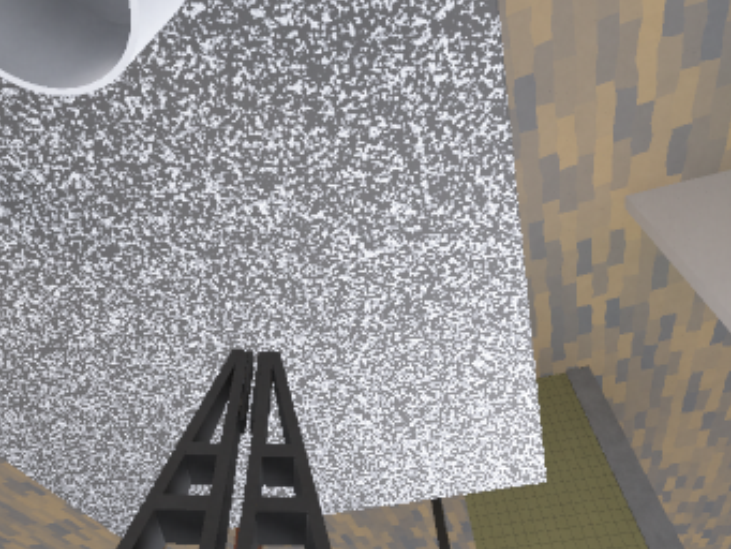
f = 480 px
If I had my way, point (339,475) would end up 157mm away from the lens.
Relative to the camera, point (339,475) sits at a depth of 620mm.
